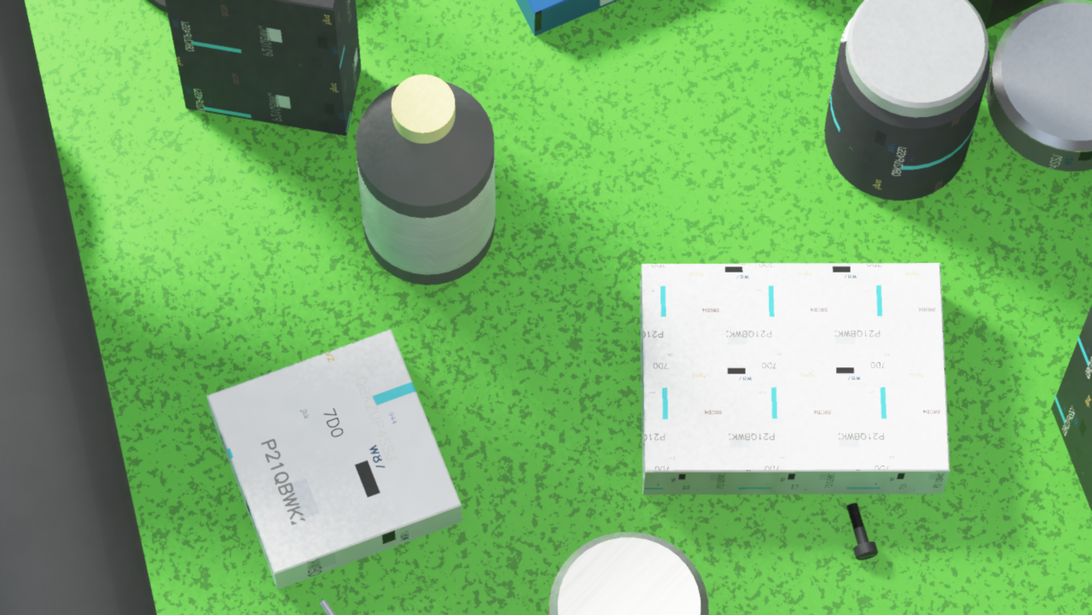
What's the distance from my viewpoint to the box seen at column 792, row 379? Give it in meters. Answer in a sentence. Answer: The camera sees the box seen at column 792, row 379 at a depth of 1.91 m.
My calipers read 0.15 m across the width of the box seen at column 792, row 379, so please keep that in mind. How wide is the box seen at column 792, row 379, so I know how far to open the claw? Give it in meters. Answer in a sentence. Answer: The width across the box seen at column 792, row 379 works out to 0.15 m.
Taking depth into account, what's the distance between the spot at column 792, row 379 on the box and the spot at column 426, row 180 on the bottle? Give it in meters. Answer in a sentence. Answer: The Euclidean distance from the spot at column 792, row 379 on the box to the spot at column 426, row 180 on the bottle measures 0.21 m.
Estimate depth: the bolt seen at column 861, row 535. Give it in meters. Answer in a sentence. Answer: The z-distance from the camera to the bolt seen at column 861, row 535 is 1.92 m.
